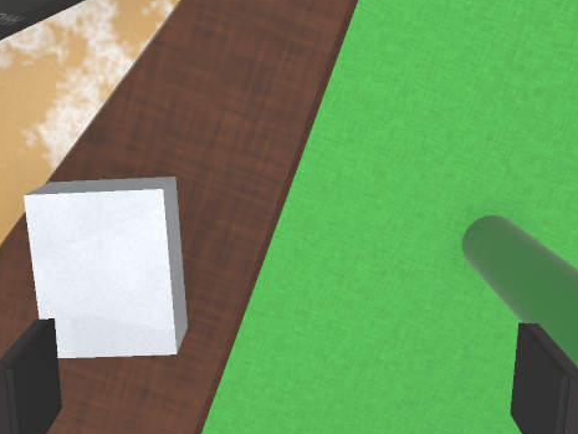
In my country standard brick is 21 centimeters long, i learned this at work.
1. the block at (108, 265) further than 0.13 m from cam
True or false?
True.
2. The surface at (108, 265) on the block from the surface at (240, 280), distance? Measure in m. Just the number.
0.036
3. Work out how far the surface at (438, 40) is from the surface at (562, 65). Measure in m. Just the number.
0.184
